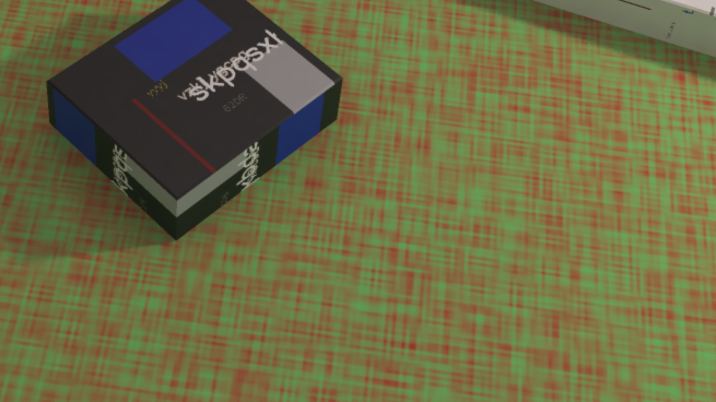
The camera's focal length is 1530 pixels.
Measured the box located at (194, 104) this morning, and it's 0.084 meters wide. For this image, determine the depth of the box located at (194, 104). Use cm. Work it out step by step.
Actual size ≈ 8.4 cm (from the question)
Edge pixels: (100, 169), (283, 31)
Size in pixels = √((283 − 100)² + (169 − 31)²) = 229 px
Distance = focal length × actual size ÷ size in pixels = 1530 × 8.4 ÷ 229 = 56.1 cm
